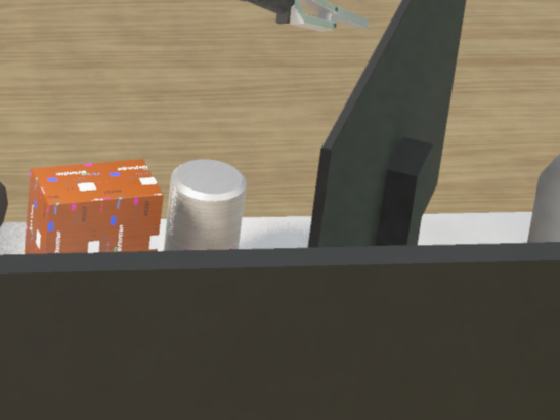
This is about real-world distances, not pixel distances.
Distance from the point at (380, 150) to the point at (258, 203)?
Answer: about 2.05 m
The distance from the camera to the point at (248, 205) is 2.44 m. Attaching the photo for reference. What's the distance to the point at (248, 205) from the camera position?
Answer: 2.44 m
